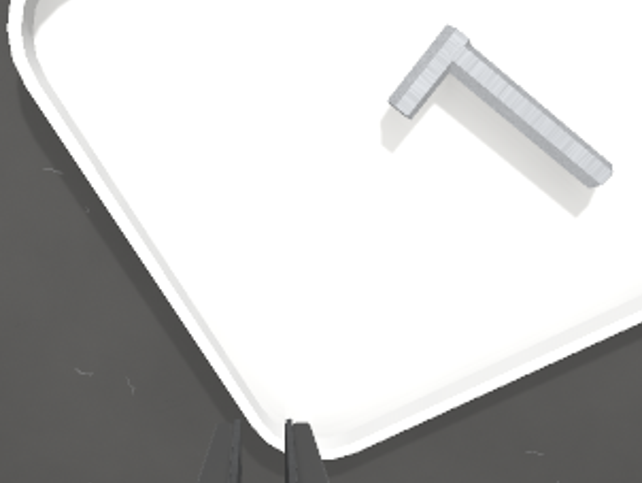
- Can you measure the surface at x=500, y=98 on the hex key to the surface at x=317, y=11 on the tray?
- 57mm
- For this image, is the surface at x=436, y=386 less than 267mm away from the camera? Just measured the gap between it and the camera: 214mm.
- Yep
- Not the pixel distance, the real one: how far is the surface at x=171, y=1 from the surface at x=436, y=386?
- 161mm
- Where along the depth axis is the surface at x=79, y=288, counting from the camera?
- 199mm
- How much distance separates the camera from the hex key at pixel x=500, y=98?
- 178mm
